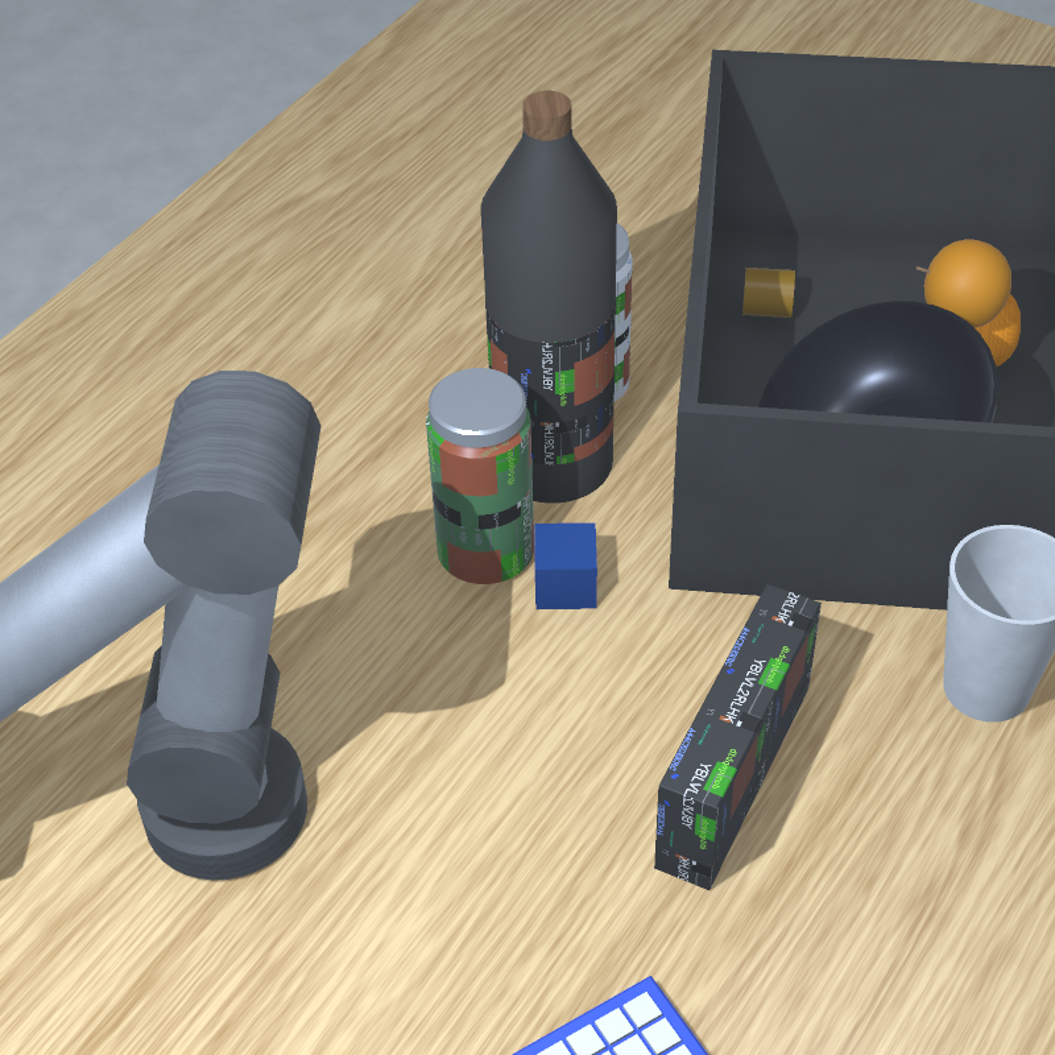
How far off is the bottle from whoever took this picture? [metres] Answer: 1.198 meters.
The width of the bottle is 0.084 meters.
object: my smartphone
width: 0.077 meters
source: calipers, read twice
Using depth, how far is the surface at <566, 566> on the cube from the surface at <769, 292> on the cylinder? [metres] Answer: 0.325 meters.
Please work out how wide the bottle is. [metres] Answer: 0.084 meters.
